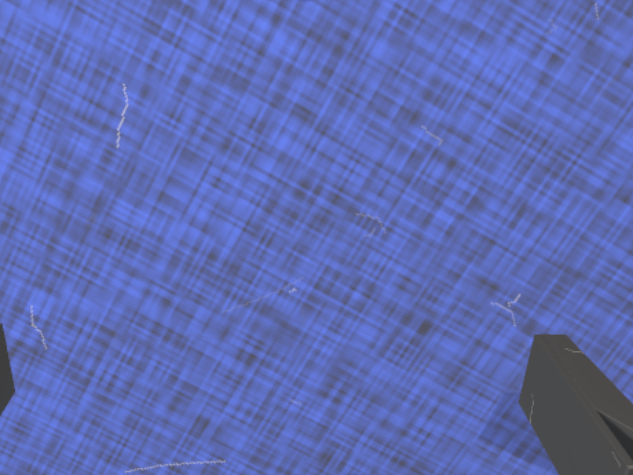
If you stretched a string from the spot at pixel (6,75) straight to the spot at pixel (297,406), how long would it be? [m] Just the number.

0.124

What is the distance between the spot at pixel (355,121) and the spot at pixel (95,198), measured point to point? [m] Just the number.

0.074

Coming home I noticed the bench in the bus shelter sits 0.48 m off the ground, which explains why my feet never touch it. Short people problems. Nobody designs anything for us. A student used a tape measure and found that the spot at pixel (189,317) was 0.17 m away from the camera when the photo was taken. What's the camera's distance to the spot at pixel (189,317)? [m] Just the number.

0.17

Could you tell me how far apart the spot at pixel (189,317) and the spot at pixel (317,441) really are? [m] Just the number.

0.055

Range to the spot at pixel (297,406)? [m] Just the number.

0.178

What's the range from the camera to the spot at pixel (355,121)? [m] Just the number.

0.158

